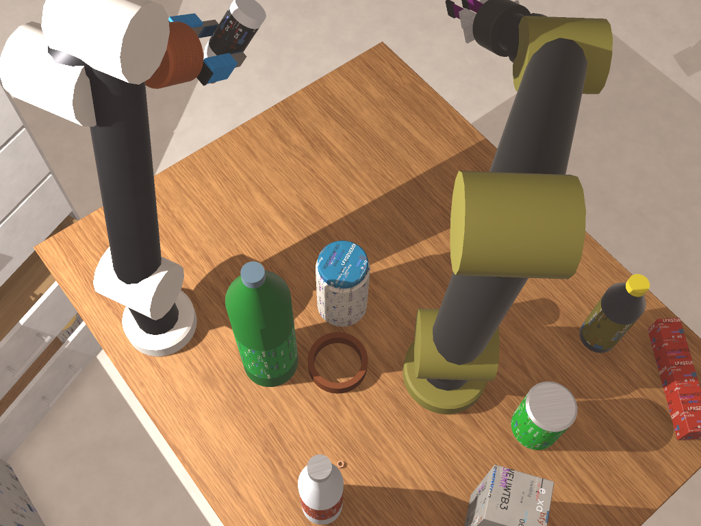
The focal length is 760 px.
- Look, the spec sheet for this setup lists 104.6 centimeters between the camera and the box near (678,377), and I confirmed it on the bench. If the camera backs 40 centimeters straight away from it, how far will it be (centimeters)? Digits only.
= 144.6
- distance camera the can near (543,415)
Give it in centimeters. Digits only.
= 95.8
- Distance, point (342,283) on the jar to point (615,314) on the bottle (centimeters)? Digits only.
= 35.9
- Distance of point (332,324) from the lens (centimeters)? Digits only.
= 110.9
